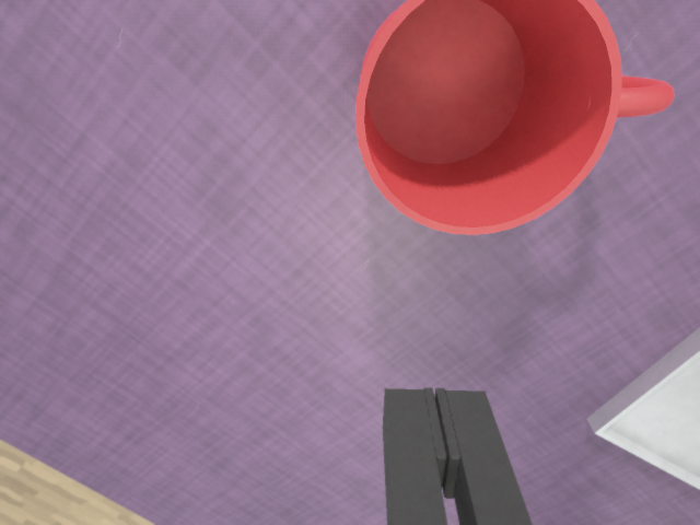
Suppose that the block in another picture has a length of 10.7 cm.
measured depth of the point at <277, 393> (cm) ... 33.8
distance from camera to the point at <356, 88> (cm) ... 23.4
